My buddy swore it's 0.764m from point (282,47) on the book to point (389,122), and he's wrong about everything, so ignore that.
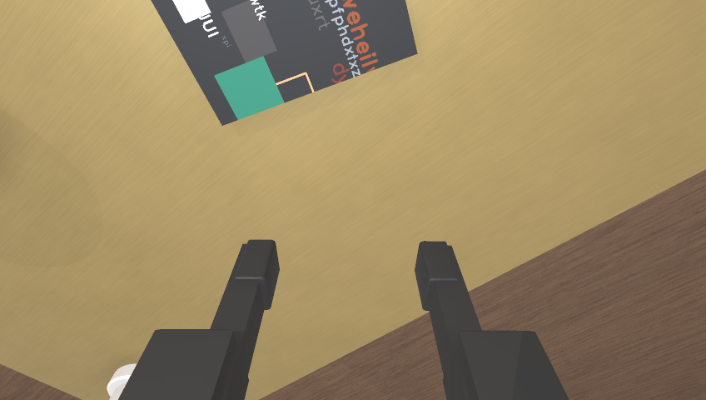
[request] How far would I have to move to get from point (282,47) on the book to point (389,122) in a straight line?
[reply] about 0.111m
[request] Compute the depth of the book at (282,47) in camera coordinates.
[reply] about 0.261m
